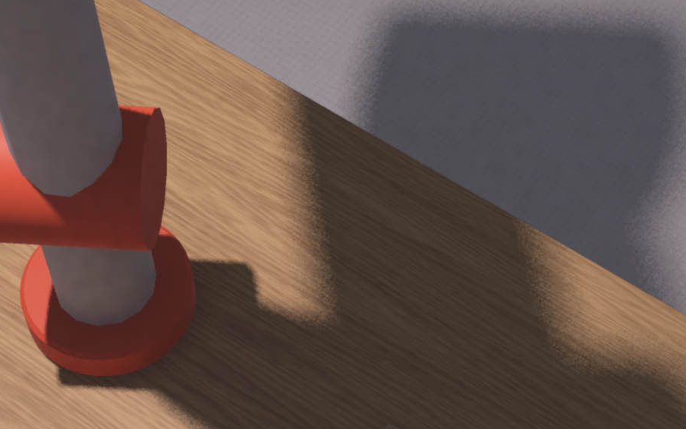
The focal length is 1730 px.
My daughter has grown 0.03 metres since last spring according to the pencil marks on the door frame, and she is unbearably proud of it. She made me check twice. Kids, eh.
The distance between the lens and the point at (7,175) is 1.24 metres.
